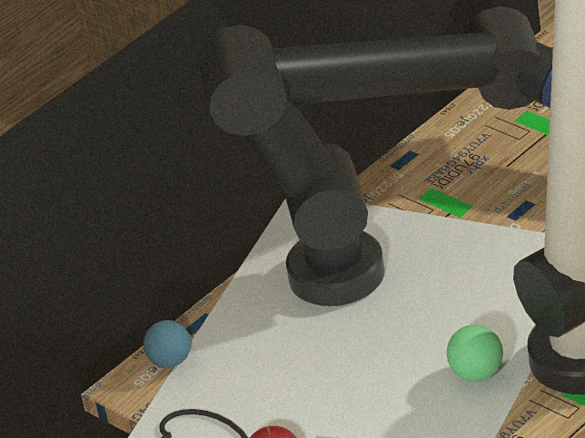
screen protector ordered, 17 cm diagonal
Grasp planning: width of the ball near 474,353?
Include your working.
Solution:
Depth ≈ 398.6 cm
Endpoints: (454, 333), (494, 372)
Size in the image = √((494 − 454)² + (372 − 333)²) = 56 px
Focal length ≈ 3410 px
Actual size = depth × size in the image / focal length = 398.6 × 56 / 3410 = 6.5 cm
